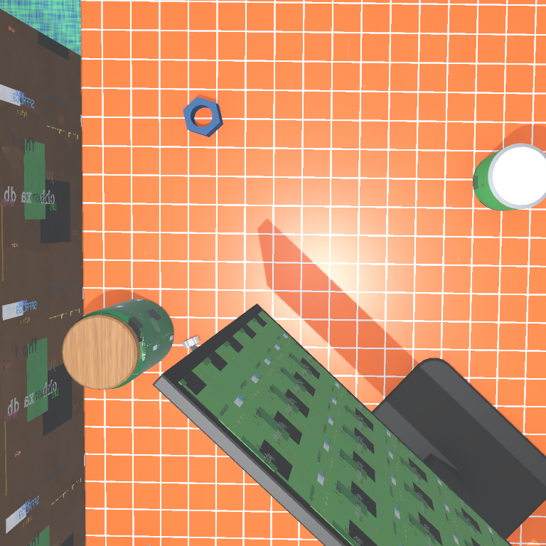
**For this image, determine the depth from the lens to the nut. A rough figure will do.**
about 88 cm

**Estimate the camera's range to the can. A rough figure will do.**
about 78 cm

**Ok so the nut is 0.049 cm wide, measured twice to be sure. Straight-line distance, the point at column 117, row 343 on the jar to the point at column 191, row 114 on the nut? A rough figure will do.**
about 28 cm

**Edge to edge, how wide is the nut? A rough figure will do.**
Roughly 5 cm. The 0.049 cm figure must have the wrong number or unit.

